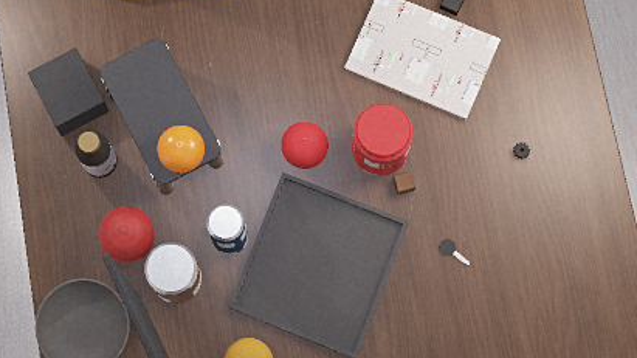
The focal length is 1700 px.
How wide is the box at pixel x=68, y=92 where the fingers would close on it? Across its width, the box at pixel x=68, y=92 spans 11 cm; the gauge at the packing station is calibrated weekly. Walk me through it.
Actual size ≈ 11.0 cm, as given
No estimate is needed, so the answer is 11.0 cm.
